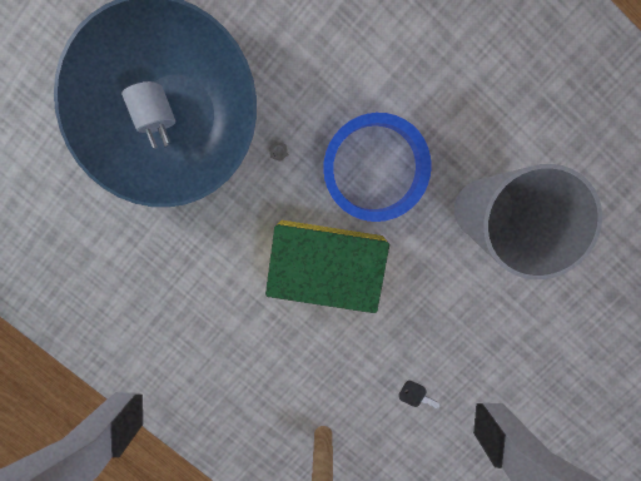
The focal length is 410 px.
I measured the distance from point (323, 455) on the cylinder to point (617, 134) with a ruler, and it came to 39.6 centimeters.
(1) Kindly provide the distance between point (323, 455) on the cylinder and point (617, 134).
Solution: 39.6 centimeters
